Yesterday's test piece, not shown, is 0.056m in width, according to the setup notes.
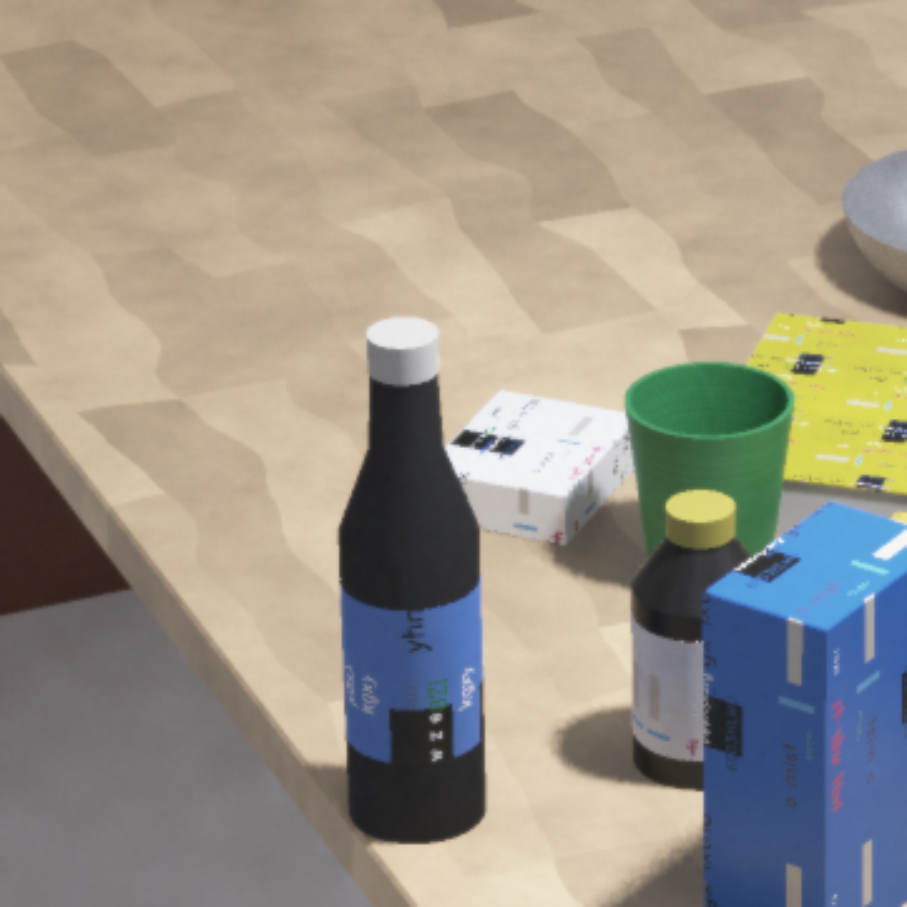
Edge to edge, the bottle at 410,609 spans 0.06m.
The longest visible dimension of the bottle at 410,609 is 0.24m.
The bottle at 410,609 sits 2.52m from the camera.
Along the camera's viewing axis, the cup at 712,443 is 2.71m out.
